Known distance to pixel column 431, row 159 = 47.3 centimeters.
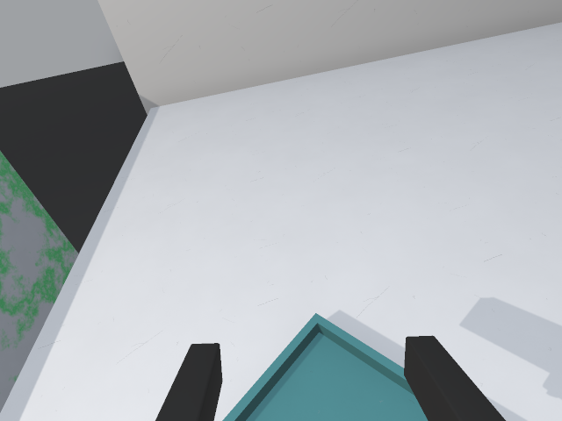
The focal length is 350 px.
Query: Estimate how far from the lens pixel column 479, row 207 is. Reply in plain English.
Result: The distance between the lens and pixel column 479, row 207 is 38.7 centimeters.
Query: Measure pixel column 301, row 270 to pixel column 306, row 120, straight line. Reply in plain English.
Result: The 3D distance between pixel column 301, row 270 and pixel column 306, row 120 comes to 35.4 centimeters.
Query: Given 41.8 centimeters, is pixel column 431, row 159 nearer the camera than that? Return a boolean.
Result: False
